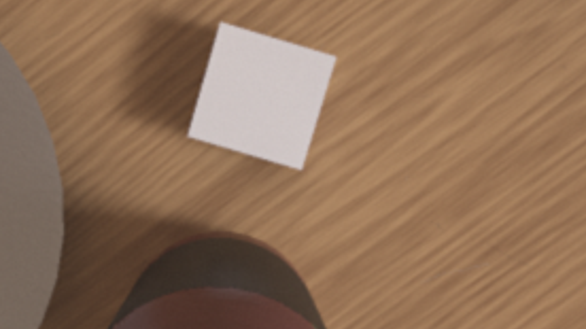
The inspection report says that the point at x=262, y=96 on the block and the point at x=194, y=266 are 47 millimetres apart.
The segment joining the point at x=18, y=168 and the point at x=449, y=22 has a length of 103 millimetres.
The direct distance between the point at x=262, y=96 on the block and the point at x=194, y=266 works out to 47 millimetres.
